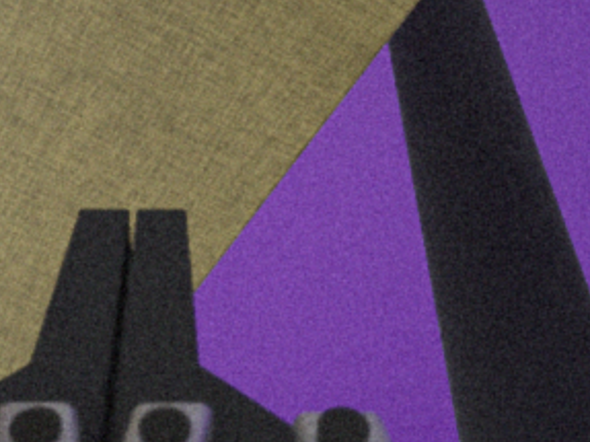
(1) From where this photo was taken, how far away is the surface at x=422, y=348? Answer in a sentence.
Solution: I'd say 161.7cm.
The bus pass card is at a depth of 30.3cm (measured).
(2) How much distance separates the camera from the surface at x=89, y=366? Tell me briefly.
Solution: 9.8cm.
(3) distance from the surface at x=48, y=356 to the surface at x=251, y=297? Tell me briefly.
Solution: 145.6cm or so.
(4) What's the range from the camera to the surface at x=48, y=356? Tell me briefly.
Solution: 9.9cm or so.
